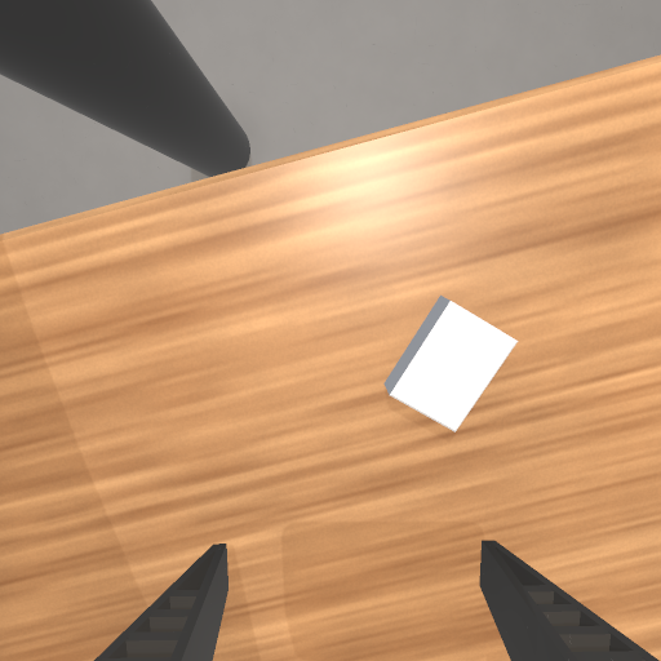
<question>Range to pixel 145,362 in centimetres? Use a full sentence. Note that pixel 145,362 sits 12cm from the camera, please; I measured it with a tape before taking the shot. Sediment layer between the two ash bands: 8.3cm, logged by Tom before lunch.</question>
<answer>Relative to the camera, pixel 145,362 sits at a depth of 12cm.</answer>
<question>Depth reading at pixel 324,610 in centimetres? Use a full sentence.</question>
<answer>Seen from the camera, pixel 324,610 lies at a depth of 13.7cm.</answer>
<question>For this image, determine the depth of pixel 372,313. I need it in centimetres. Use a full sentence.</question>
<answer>The distance from the camera to pixel 372,313 is 12cm.</answer>
